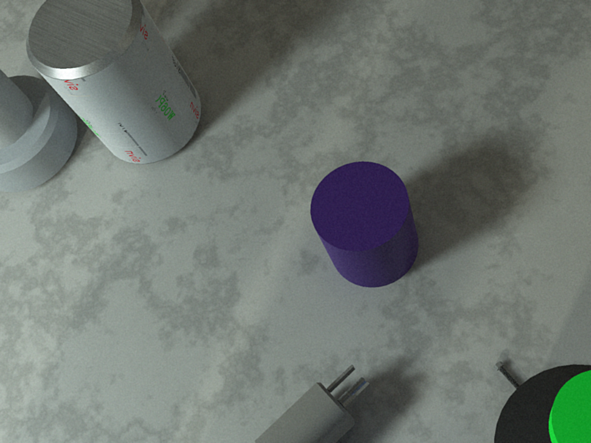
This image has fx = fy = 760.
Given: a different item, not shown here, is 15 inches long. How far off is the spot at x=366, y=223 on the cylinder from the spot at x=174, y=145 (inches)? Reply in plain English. Just about 6.7 inches.
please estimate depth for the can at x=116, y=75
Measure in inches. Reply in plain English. The depth is 17.4 inches.
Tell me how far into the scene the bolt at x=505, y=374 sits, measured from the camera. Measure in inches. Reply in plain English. It's 16.2 inches away.
